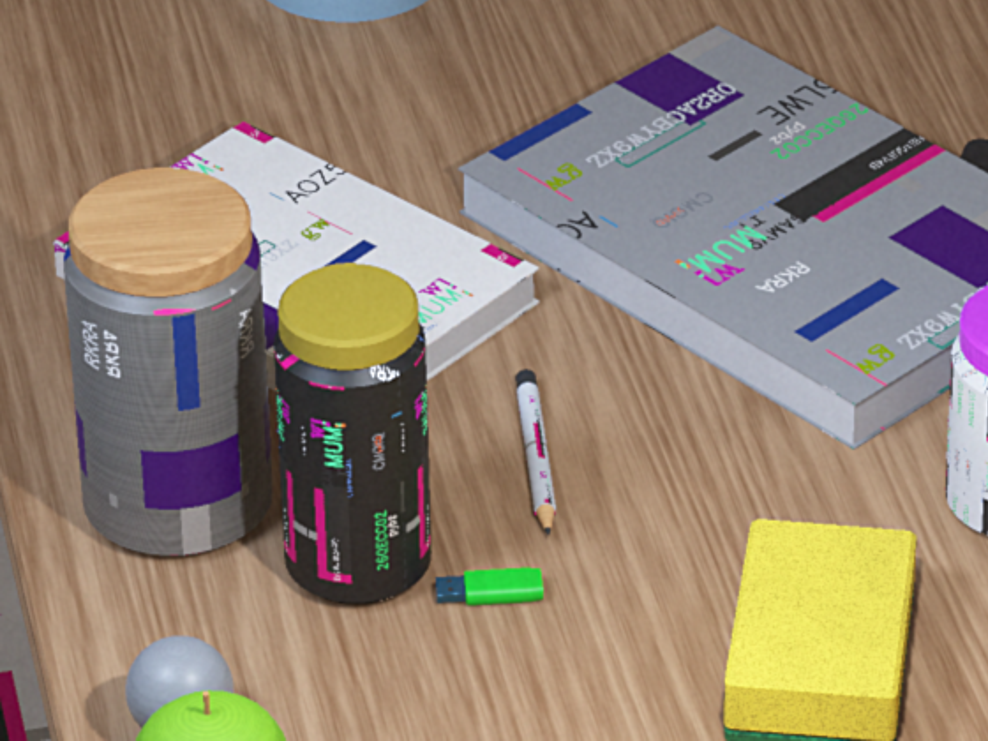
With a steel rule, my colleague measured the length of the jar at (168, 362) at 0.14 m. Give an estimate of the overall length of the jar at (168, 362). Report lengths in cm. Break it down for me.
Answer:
Physical size = 14.0 cm (given)
No estimate is needed, so the answer is 14.0 cm.
